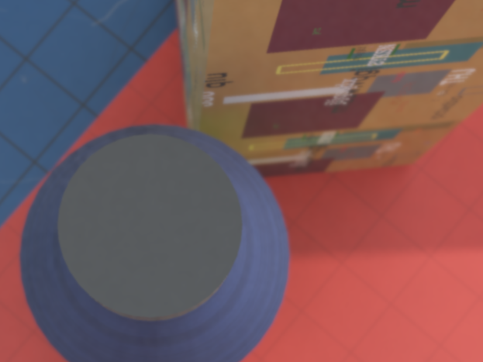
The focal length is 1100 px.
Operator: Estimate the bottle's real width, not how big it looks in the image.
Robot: About 5.4 cm
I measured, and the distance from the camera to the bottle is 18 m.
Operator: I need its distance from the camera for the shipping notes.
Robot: It looks closer to 17.7 cm, so I'd double-check that 18 m.
